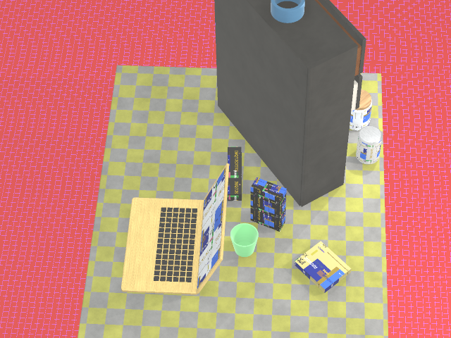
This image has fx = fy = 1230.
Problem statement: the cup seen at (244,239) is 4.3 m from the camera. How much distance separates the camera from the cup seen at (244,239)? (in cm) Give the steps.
Distance from the camera = 430.0 cm (your figure)
So the depth is 430.0 cm.
